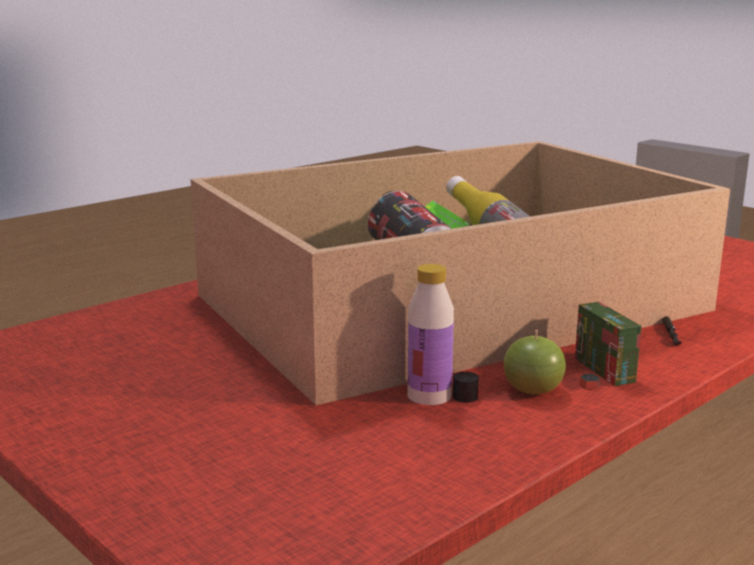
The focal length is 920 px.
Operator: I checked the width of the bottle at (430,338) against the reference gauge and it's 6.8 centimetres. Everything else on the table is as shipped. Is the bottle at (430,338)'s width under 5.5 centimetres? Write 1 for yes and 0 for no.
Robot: 0
